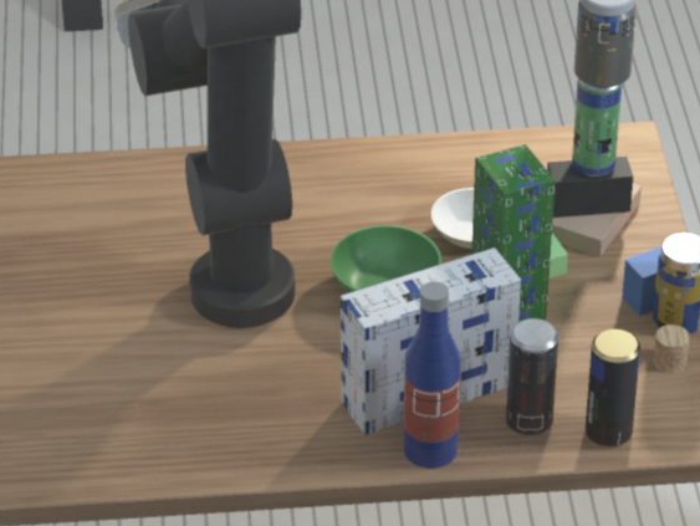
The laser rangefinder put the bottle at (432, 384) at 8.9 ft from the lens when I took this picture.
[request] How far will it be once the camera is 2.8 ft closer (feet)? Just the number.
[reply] 6.1
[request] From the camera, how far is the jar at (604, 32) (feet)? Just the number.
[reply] 9.6
